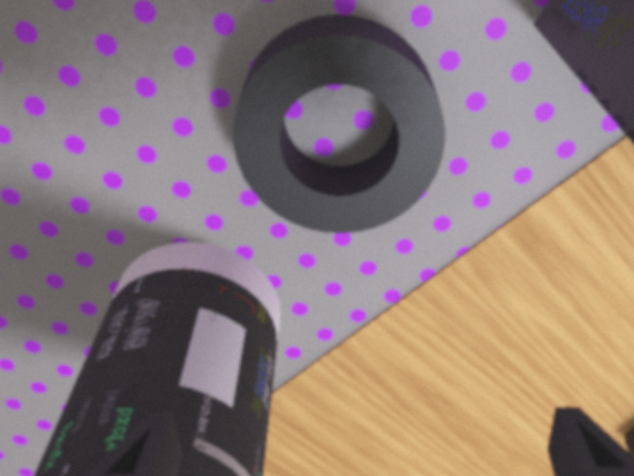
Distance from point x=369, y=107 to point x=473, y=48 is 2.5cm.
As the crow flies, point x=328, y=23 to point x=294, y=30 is 0.7cm.
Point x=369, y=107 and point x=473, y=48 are 2.5cm apart.
